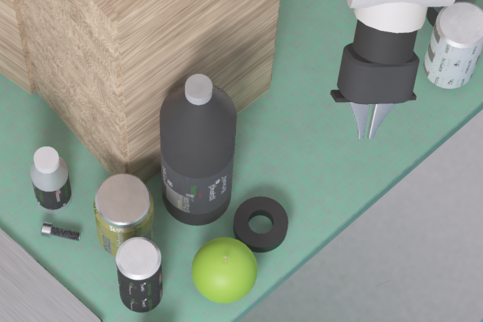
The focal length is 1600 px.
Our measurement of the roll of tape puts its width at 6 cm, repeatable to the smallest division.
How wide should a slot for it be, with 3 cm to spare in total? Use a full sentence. That would be 9 cm.
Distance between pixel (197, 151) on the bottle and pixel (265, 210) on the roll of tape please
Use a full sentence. From pixel (197, 151) on the bottle to pixel (265, 210) on the roll of tape it is 20 cm.
